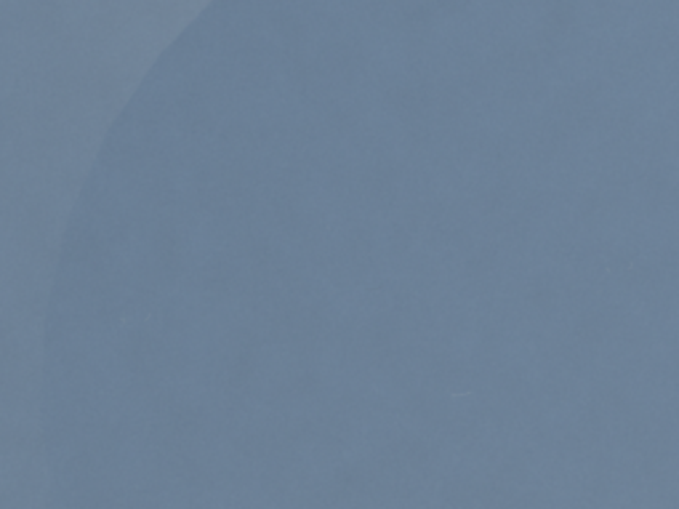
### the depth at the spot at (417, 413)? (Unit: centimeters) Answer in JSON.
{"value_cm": 27.6}

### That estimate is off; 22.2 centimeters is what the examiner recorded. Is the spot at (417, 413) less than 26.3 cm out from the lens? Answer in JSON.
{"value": true}

